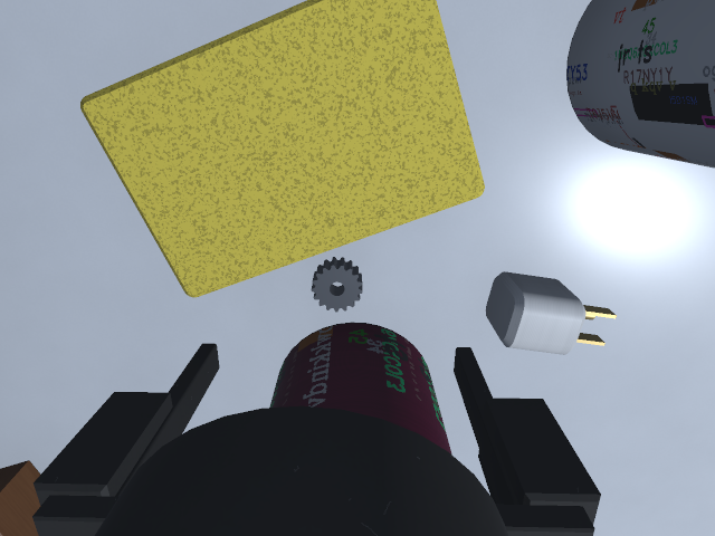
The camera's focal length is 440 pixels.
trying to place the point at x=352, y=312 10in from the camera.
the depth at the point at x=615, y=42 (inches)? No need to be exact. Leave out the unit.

5

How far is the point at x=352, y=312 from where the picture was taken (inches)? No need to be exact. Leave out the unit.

8

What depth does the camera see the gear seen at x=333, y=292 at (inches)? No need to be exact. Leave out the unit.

7

